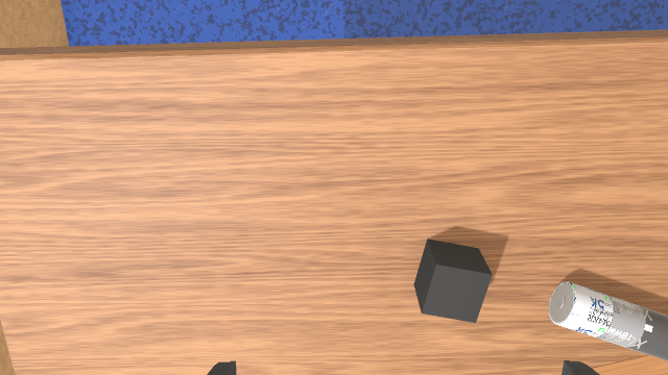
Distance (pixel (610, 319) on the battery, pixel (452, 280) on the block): 79 mm
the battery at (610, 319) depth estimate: 266 mm
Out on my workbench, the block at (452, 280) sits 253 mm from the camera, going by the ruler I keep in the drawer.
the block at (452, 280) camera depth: 253 mm
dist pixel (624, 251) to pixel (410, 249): 102 mm
